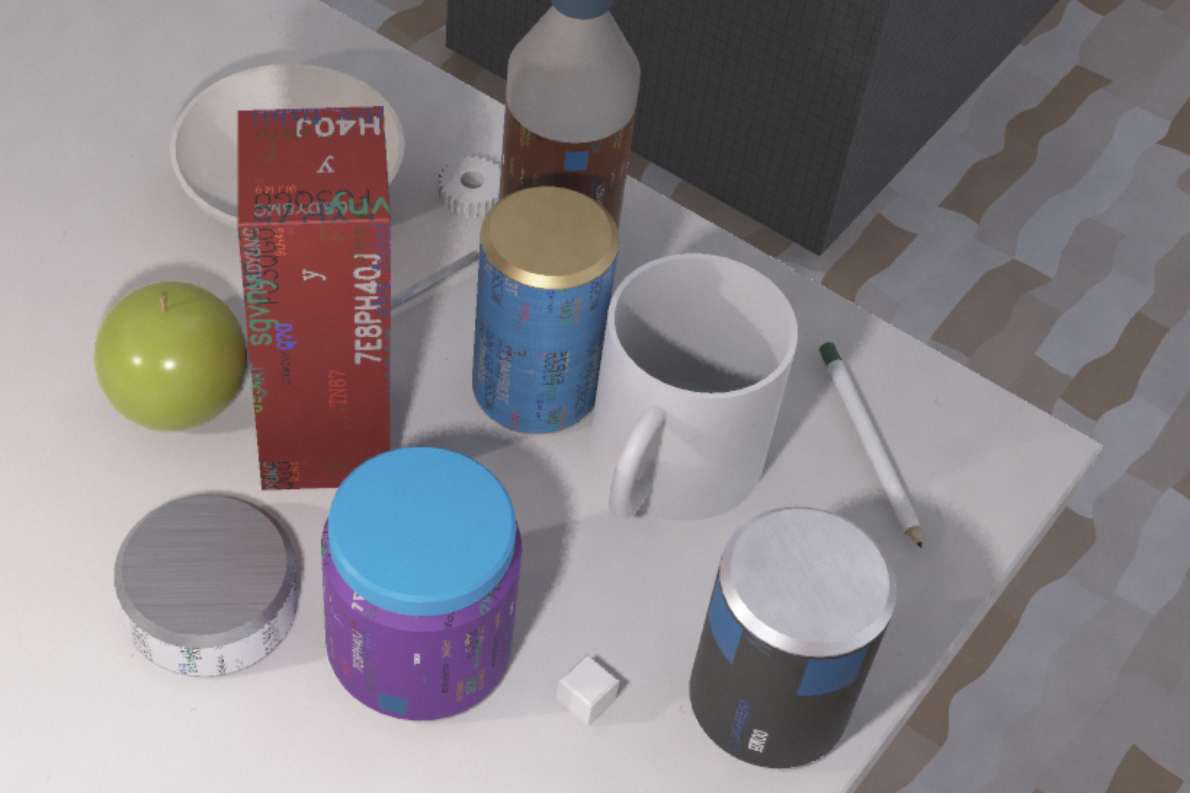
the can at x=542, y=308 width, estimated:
62 mm
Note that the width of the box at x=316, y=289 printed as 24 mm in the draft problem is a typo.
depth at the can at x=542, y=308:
881 mm
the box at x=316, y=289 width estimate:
65 mm
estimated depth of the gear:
1067 mm
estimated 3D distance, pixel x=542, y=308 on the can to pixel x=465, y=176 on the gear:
207 mm
